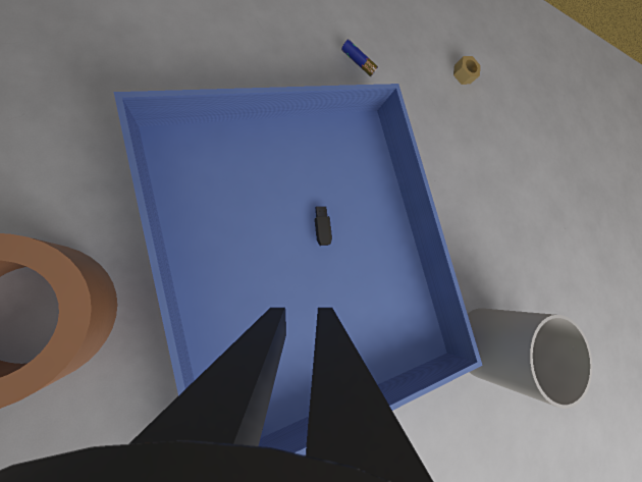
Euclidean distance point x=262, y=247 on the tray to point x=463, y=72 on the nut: 38 cm
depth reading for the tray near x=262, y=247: 28 cm
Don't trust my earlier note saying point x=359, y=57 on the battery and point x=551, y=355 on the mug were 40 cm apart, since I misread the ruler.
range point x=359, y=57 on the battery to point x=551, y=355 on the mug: 42 cm
